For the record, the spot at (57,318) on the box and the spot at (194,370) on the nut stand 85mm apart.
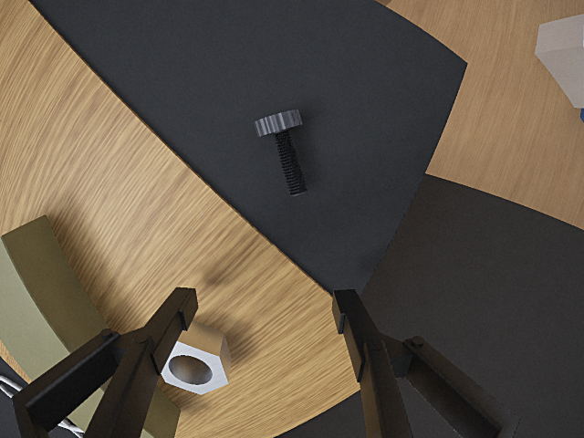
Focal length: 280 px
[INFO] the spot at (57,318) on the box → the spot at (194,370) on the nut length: 85mm
